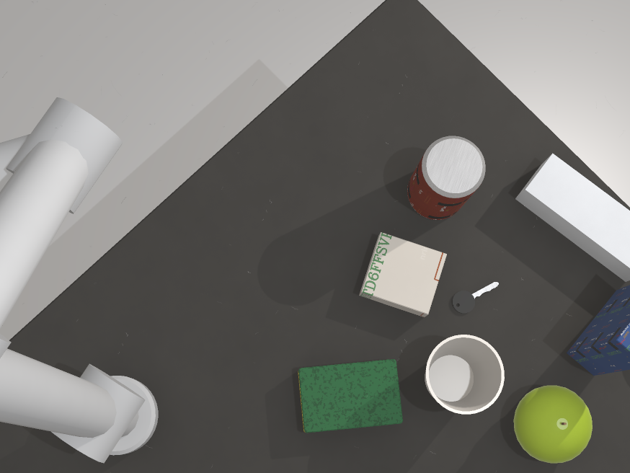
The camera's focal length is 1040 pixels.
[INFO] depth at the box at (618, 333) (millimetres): 1012
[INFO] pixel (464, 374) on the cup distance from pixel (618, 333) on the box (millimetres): 198
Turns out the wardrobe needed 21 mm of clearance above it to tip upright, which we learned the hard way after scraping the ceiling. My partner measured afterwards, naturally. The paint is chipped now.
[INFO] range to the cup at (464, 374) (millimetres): 1152
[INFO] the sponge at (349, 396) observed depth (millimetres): 1119
